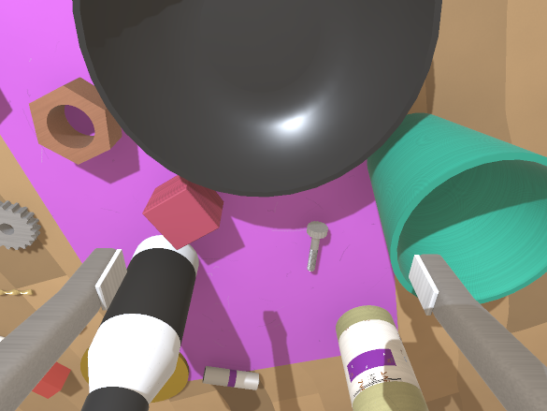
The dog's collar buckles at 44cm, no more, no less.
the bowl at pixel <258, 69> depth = 19.9cm
